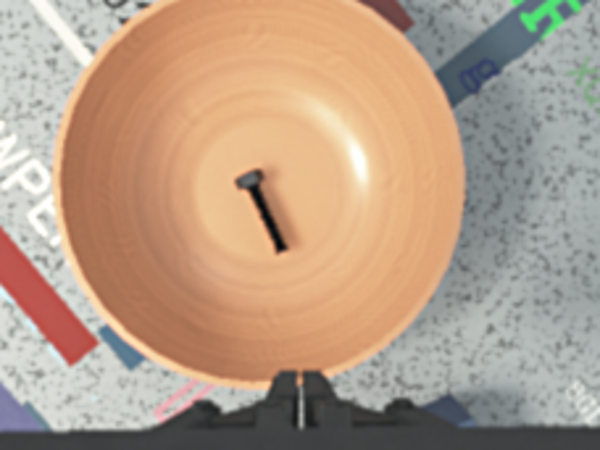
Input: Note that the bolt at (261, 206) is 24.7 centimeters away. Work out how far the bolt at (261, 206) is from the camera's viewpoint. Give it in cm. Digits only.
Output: 24.7
